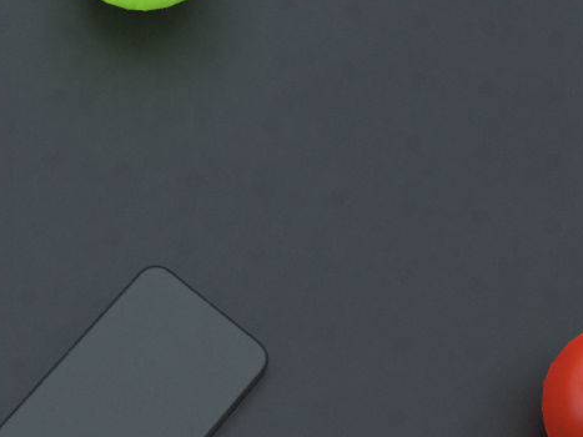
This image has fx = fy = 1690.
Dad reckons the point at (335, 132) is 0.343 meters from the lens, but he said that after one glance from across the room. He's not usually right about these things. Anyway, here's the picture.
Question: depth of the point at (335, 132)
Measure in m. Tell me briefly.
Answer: It's 0.807 m away.

